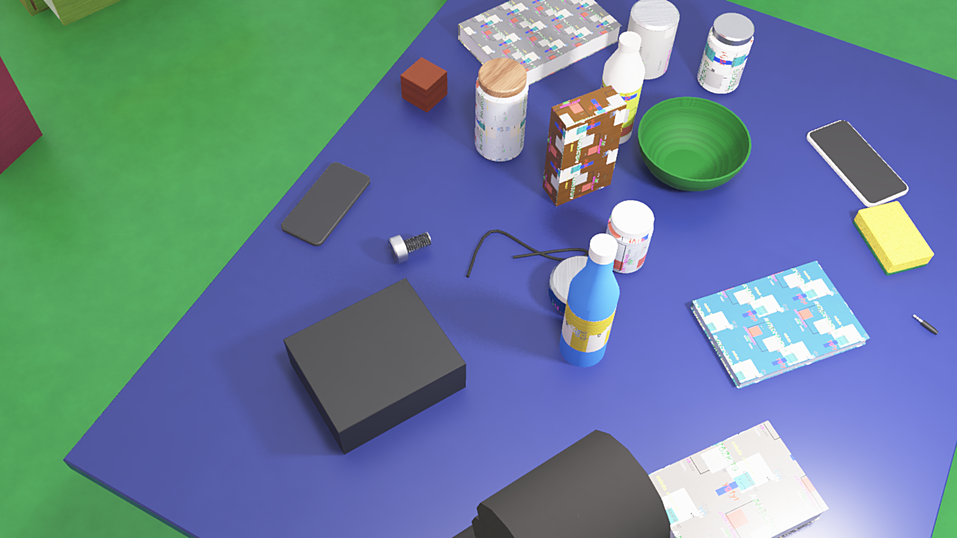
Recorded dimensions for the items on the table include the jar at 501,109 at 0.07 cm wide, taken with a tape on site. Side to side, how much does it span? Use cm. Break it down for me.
0.07 cm can't be right, so I'll go by the picture.
Distance ≈ 134.2 cm
Edge pixels: (475, 108), (525, 110)
Size in pixels = √((525 − 475)² + (110 − 108)²) = 50 px
Focal length ≈ 950 px
True size = distance × size in pixels / focal length = 134.2 × 50 / 950 = 7.1 cm
